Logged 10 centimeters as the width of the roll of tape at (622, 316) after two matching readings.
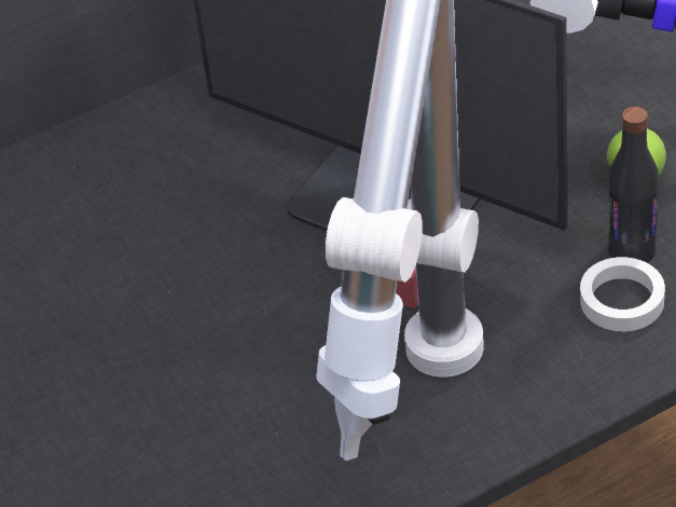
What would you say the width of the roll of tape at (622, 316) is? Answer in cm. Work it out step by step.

True size = 10.0 cm (given)
No estimate is needed, so the answer is 10.0 cm.
